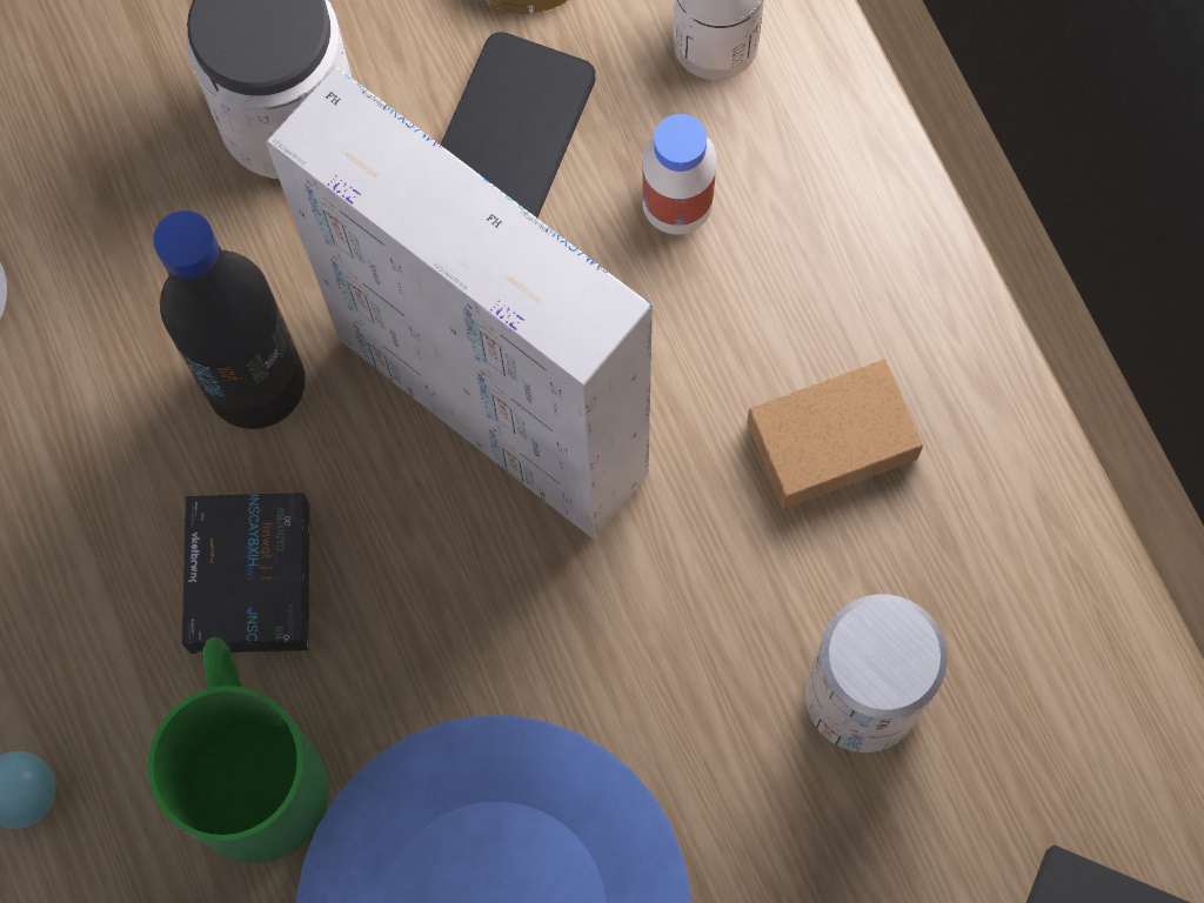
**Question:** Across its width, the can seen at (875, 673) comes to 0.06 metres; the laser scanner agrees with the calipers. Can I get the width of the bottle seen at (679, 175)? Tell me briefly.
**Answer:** 0.04 metres

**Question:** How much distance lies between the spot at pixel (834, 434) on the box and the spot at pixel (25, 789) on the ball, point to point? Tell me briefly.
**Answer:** 0.47 metres

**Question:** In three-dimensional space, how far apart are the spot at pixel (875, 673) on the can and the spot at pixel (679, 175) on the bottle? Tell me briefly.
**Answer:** Straight line: 0.3 metres.

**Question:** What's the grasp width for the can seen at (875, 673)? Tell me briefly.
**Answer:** 0.06 metres, as you mentioned.

